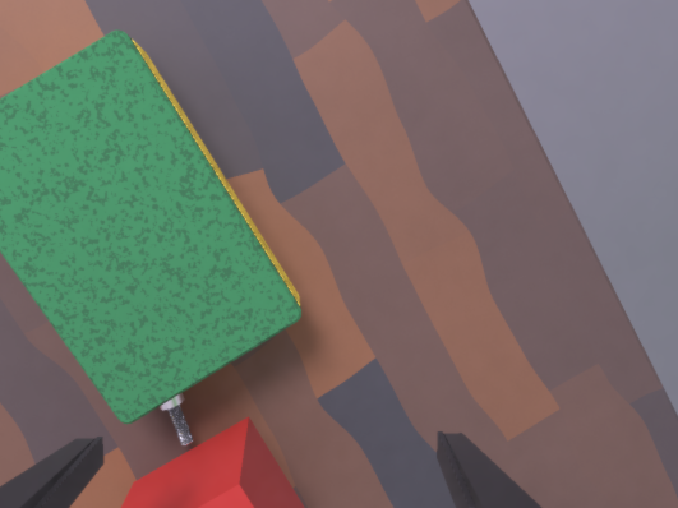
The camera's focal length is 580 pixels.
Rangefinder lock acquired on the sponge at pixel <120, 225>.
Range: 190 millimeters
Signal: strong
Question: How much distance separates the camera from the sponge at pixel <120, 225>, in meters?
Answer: That's given as 0.19 metres.

